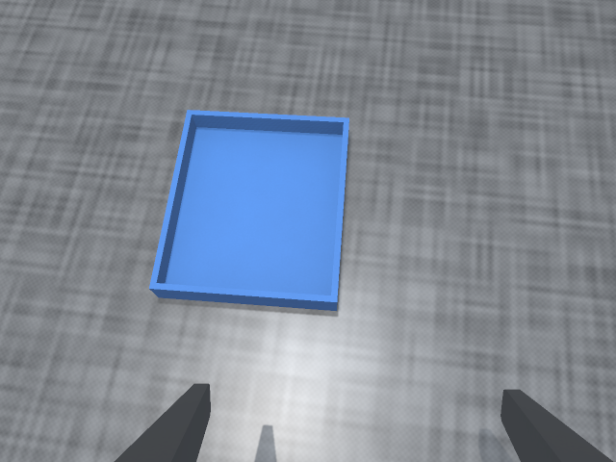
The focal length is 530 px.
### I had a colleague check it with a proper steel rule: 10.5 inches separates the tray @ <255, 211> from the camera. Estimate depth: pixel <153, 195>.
Depth: 10.9 inches.

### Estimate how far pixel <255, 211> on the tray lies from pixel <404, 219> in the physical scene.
It comes to 2.9 inches.

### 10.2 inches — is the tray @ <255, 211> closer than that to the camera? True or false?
False.

